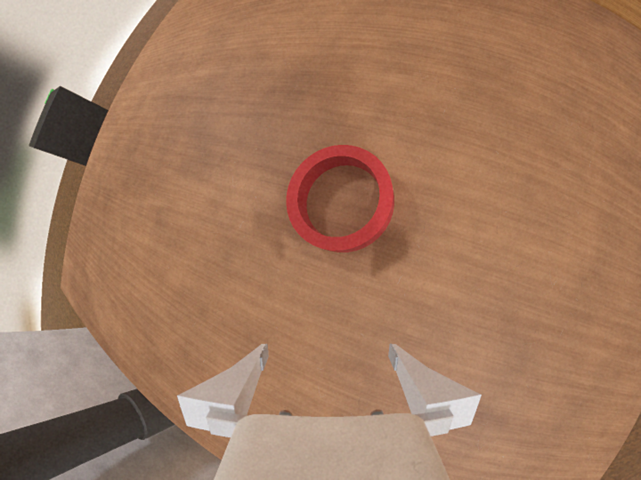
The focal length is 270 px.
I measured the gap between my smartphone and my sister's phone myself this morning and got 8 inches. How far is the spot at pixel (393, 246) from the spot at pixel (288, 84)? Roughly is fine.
About 9 inches

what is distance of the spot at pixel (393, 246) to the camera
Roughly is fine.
About 10 inches

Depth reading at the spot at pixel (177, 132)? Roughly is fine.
About 14 inches

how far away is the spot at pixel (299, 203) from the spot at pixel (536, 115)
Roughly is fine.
About 11 inches

